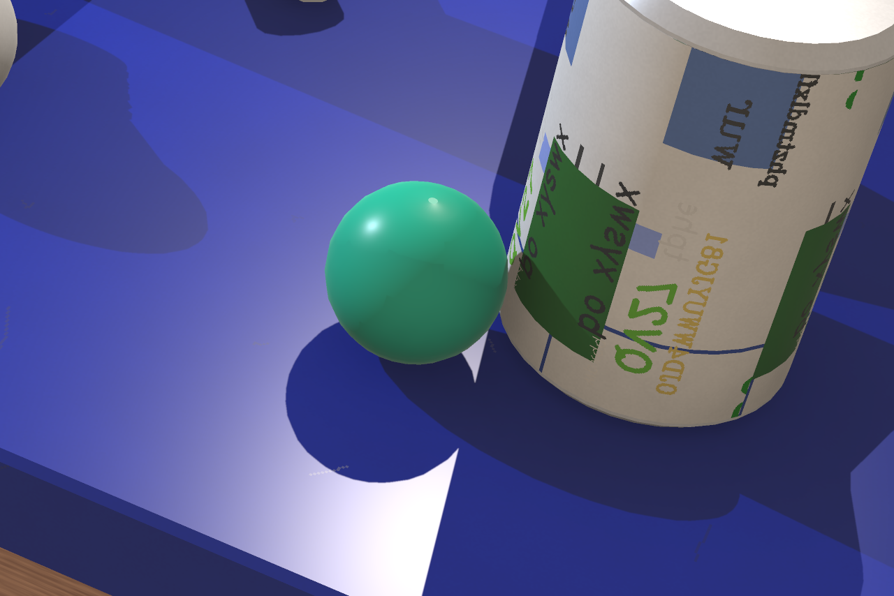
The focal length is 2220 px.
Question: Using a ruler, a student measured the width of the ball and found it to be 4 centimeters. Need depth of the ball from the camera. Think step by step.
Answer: Physical size = 4.0 cm, as given
Endpoints: (352, 208), (480, 336)
Size in pixels = √((480 − 352)² + (336 − 208)²) = 181 px
Depth = focal length × physical size / size in pixels = 2220 × 4.0 / 181 = 49.1 cm
